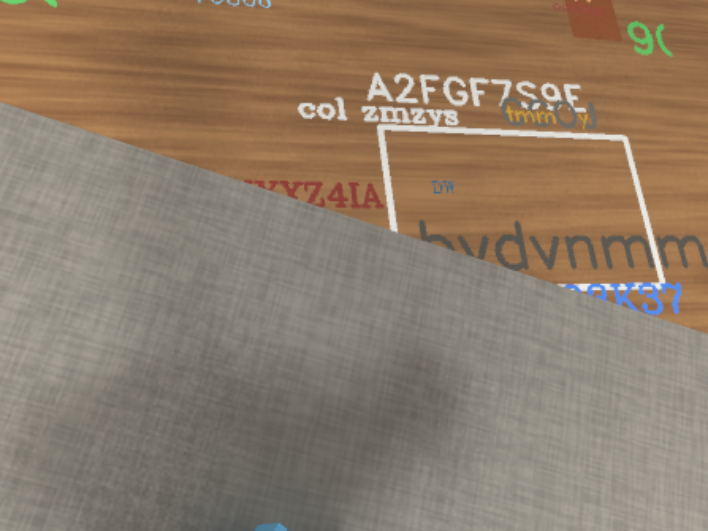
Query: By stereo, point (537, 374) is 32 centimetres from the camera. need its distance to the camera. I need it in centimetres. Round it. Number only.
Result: 32
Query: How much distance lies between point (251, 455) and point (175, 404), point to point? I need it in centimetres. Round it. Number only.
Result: 4
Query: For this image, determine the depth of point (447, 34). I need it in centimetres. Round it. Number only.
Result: 38
